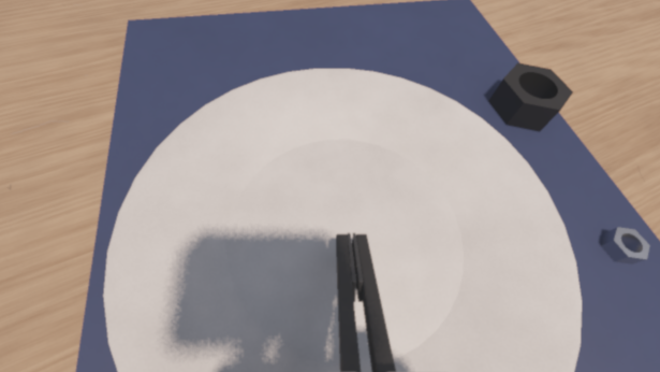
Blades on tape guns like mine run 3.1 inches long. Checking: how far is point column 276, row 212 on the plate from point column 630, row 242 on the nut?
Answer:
7.4 inches
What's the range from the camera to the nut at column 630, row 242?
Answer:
6.5 inches
